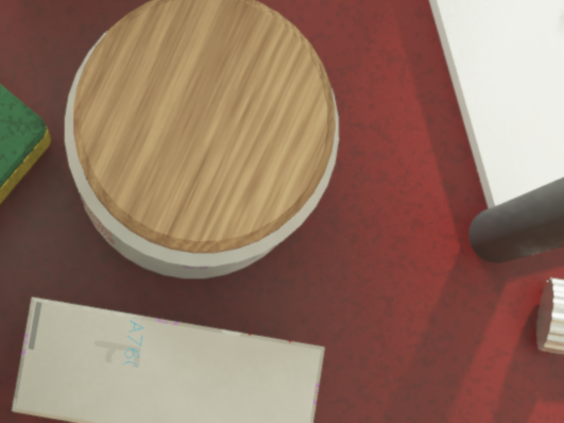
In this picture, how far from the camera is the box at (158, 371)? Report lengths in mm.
423 mm
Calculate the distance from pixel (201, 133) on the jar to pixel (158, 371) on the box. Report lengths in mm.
54 mm
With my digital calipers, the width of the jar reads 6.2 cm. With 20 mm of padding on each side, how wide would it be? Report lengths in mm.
102 mm
